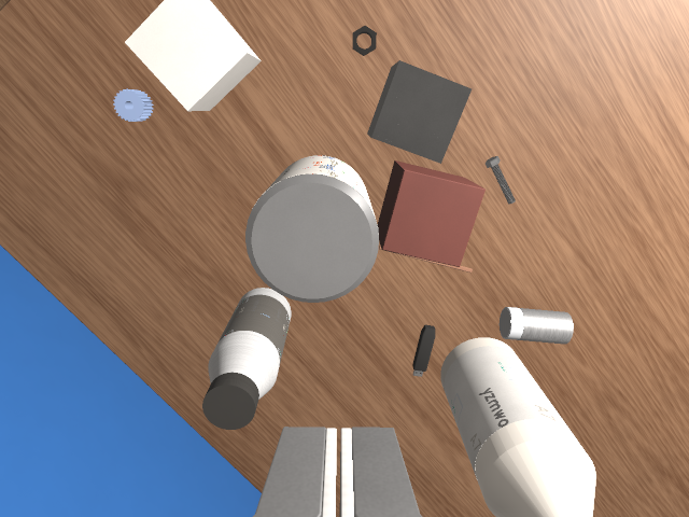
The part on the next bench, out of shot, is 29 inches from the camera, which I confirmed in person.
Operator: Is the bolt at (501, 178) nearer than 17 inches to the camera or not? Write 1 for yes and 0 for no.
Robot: 1
